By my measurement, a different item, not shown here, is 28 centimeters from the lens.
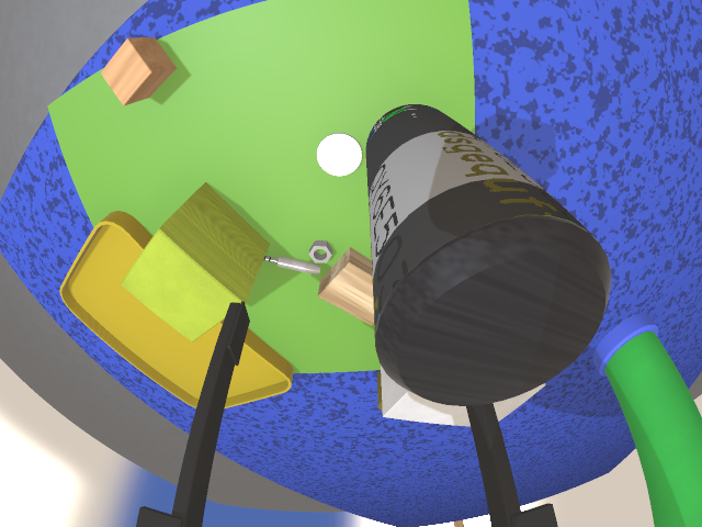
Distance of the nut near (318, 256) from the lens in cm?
20.3 cm from the camera.
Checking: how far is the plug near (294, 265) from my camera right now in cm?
Depth: 20.4 cm.
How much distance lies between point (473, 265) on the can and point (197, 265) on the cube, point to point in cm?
Around 13.4 cm.
